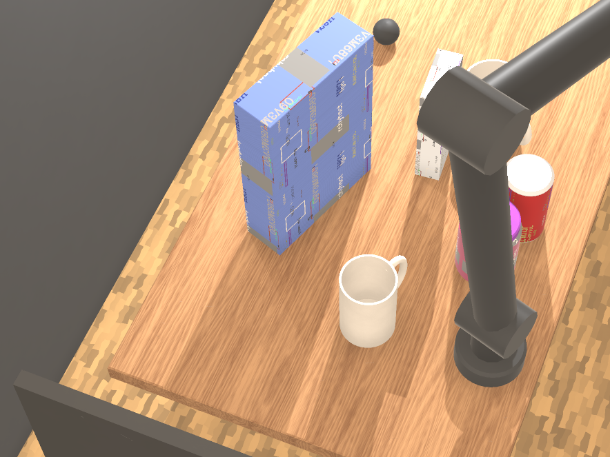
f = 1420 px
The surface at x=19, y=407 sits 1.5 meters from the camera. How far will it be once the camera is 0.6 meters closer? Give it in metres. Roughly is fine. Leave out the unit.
0.9
